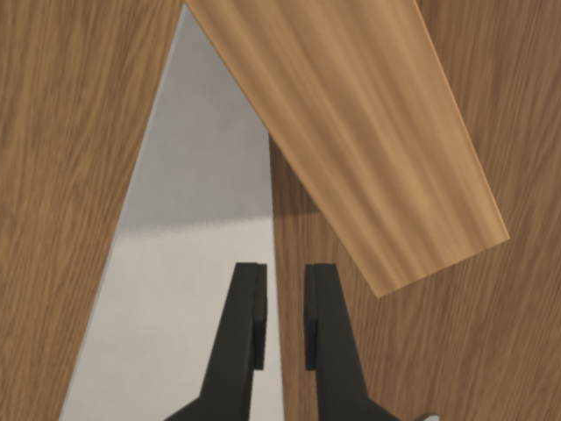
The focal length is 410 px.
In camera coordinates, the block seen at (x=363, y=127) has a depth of 4.4 inches.
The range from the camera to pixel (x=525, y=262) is 8.5 inches.
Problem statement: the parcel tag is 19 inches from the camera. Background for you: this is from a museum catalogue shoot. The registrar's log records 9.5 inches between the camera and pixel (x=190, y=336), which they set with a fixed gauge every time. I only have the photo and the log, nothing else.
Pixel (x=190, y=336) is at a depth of 9.5 inches.
